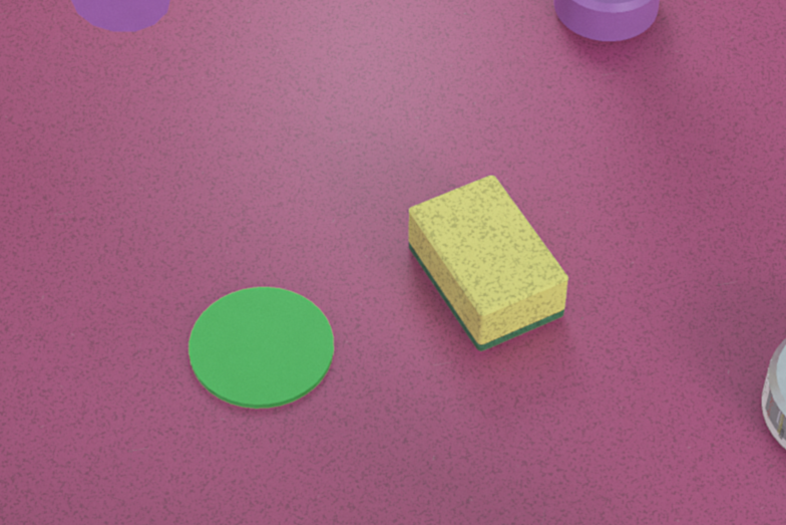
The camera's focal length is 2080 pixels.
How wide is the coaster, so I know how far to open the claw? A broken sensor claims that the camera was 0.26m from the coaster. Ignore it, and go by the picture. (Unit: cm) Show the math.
Distance ≈ 122.4 cm
Opposite edges: (189, 347), (333, 347)
Size in pixels = 333 - 189 = 144 px
Actual size = distance * size in pixels / focal length = 122.4 * 144 / 2080 = 8.5 cm
